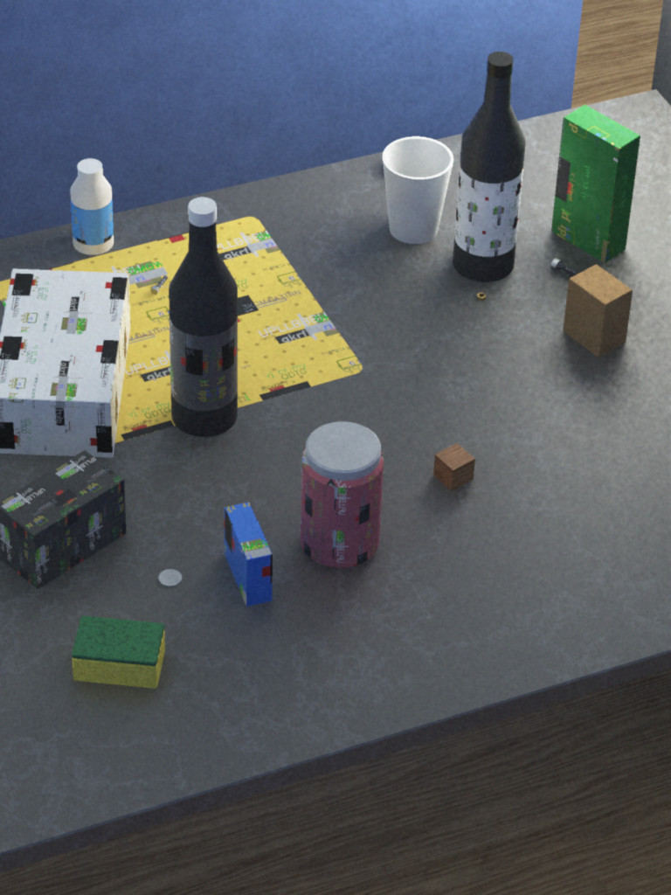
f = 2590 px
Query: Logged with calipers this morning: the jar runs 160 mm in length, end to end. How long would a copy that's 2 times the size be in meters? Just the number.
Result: 0.32
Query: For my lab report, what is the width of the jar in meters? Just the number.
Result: 0.08
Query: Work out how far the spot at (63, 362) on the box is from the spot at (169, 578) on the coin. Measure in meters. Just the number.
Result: 0.3
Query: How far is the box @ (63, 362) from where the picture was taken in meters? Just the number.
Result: 2.89
